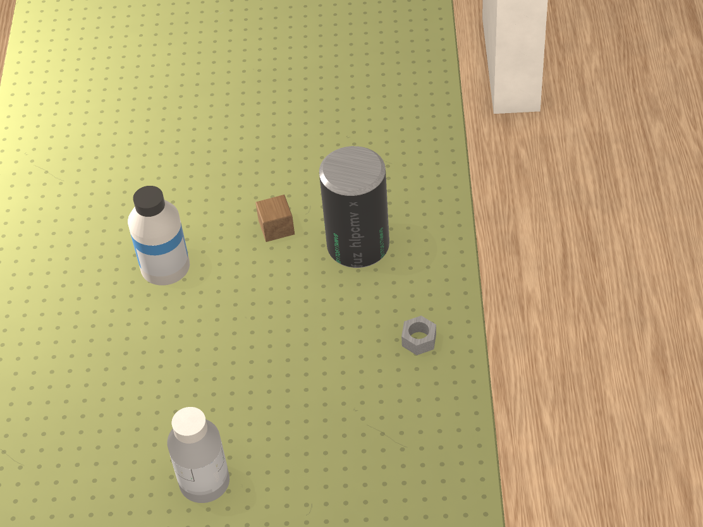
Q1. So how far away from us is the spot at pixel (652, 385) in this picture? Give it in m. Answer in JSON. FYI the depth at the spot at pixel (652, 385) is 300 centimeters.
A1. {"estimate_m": 3}

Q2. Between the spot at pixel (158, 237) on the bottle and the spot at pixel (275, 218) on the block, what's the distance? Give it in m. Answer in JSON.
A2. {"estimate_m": 0.18}

